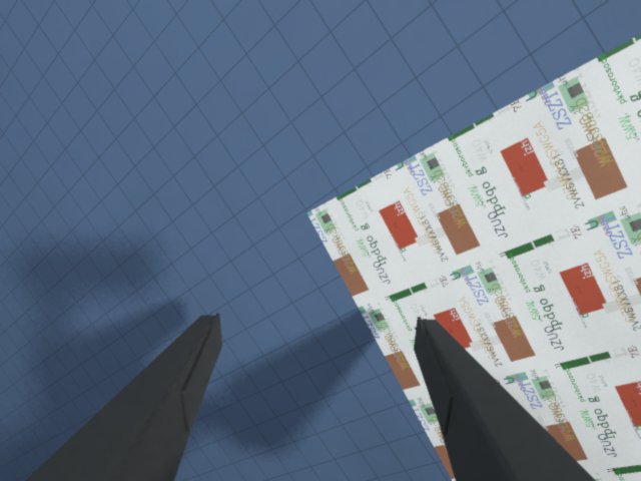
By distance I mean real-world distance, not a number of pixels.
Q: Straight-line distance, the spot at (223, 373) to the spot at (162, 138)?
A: 13.1 centimeters
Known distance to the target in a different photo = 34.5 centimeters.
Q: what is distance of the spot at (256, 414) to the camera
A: 22.9 centimeters
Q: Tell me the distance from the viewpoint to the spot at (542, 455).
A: 8.3 centimeters
